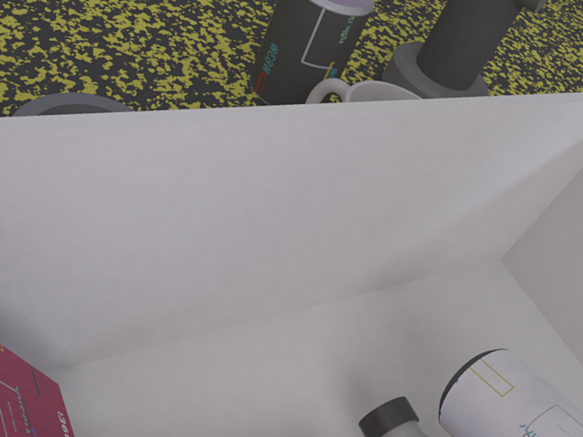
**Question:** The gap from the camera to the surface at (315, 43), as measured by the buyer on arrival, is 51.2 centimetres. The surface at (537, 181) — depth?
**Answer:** 43.9 centimetres from the camera.

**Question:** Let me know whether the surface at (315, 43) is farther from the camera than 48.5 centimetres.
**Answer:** yes

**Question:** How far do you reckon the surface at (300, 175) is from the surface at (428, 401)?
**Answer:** Straight line: 18.8 centimetres.

